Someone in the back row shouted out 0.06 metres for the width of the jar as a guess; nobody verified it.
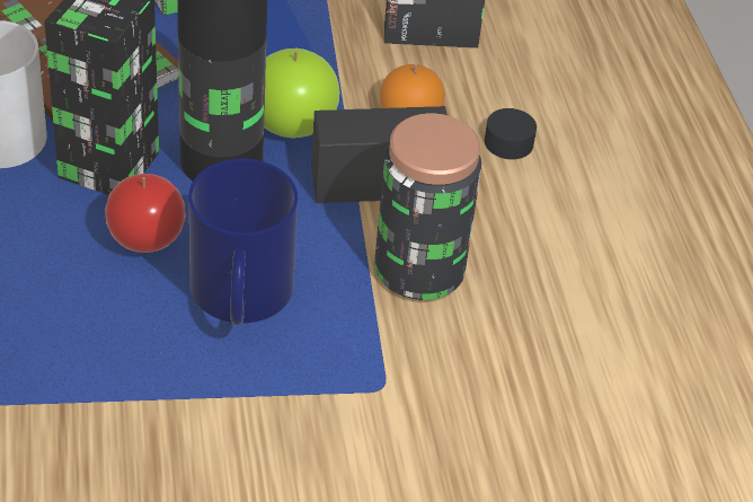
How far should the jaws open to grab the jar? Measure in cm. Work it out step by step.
Distance ≈ 128.4 cm
Endpoints: (380, 202), (474, 211)
Size in pixels = √((474 − 380)² + (211 − 202)²) = 94 px
Focal length ≈ 1600 px
True size = distance × size in pixels / focal length = 128.4 × 94 / 1600 = 7.5 cm
